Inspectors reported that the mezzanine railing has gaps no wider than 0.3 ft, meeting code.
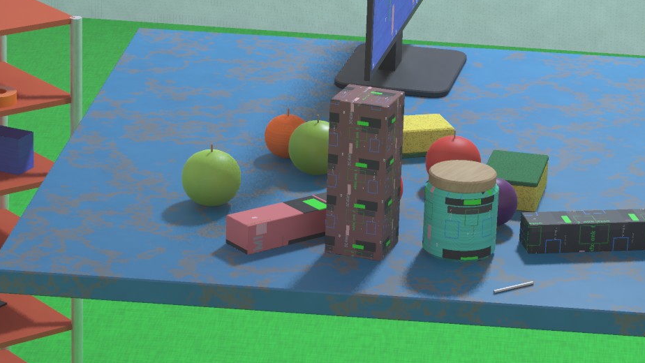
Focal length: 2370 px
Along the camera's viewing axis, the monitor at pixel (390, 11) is 11 ft out.
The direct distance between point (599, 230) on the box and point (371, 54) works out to 1.7 ft.
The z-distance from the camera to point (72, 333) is 13.7 ft.
